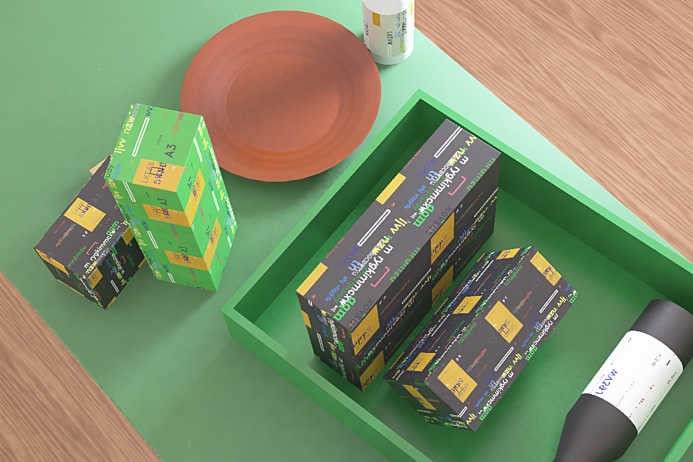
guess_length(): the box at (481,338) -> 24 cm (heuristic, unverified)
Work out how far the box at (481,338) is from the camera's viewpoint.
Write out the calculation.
Physical size ≈ 18.2 cm
Edge pixels: (420, 414), (545, 261)
Size in the image = √((545 − 420)² + (414 − 261)²) = 198 px
Focal length ≈ 1110 px
Depth = focal length × physical size ÷ size in the image = 1110 × 18.2 ÷ 198 = 102.0 cm
